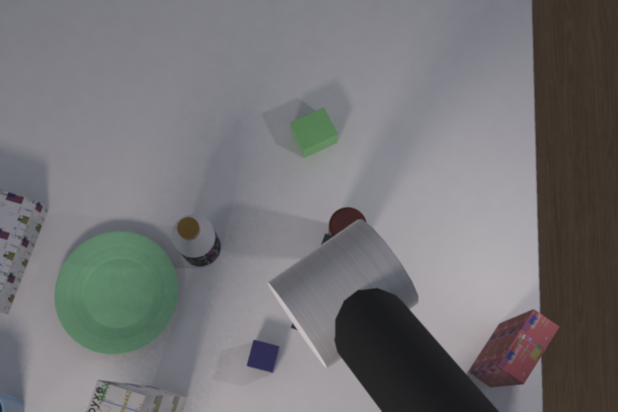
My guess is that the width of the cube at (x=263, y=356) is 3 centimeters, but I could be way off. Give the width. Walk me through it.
Depth ≈ 114.0 cm
Endpoints: (249, 353), (276, 359)
Apparent span = √((276 - 249)² + (359 - 353)²) = 28 px
Focal length ≈ 790 px
Physical span = depth · apparent span / focal length = 114.0 · 28 / 790 = 4.0 cm
